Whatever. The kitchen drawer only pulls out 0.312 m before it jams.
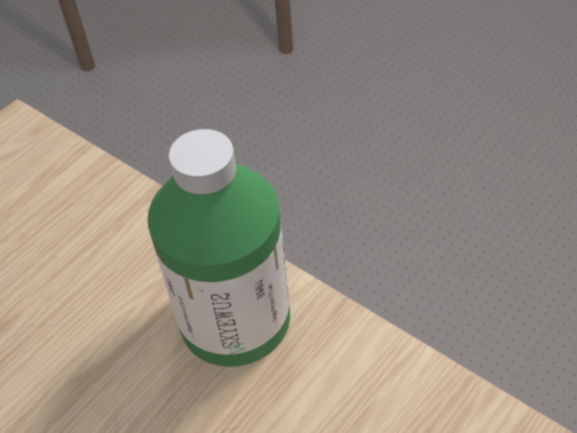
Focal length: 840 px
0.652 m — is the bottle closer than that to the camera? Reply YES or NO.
YES
